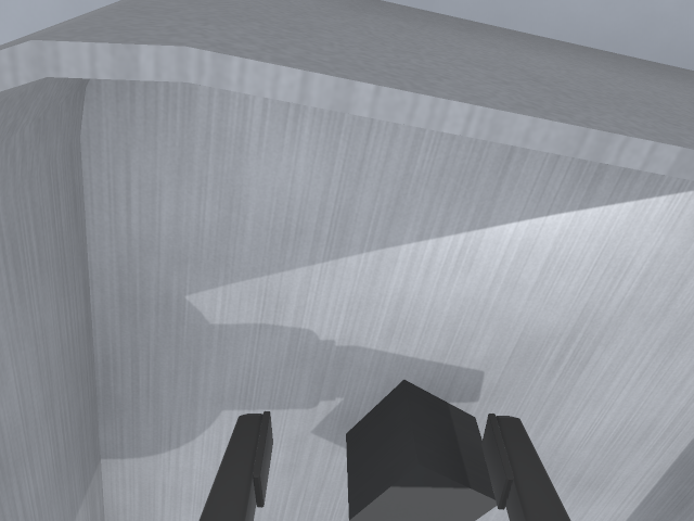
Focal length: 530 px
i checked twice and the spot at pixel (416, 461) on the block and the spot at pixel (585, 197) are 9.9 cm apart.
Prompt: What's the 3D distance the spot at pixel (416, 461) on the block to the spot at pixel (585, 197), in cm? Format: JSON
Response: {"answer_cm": 9.9}

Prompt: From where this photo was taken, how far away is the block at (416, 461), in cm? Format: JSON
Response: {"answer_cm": 17.2}

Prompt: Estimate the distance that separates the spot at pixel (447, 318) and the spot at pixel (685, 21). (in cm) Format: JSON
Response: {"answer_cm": 11}

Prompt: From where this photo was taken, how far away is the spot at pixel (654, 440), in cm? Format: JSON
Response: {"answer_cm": 22.6}

